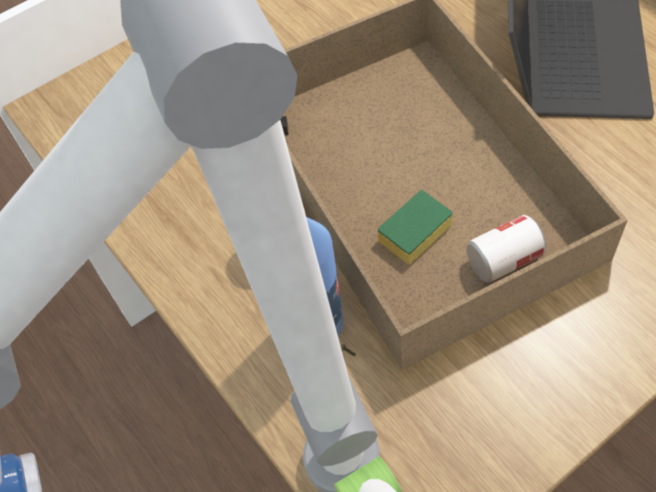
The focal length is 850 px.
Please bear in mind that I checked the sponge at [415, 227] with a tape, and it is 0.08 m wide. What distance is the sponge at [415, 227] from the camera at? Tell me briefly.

1.41 m from the camera.

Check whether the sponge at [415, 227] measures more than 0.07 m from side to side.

Yes.

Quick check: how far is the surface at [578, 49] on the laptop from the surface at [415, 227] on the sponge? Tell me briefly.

0.54 m

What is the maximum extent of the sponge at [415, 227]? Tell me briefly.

0.12 m end to end.

